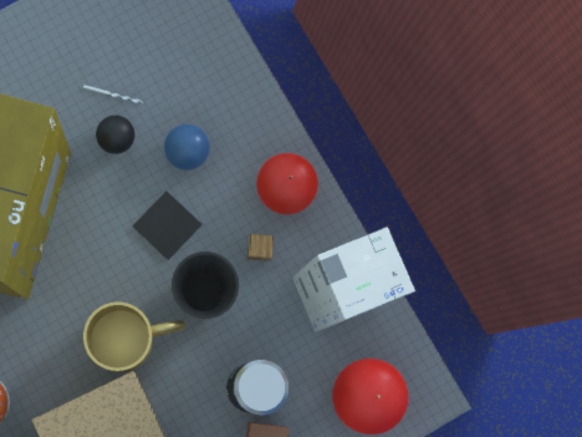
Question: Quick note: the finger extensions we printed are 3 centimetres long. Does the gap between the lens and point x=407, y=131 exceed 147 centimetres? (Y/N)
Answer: Y

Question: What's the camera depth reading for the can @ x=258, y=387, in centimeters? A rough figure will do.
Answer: Estimated at 106 centimetres.

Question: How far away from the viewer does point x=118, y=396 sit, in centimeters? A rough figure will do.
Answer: Point x=118, y=396 sits about 109 centimetres away.

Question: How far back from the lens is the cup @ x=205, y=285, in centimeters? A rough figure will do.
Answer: I'd estimate 120 centimetres.

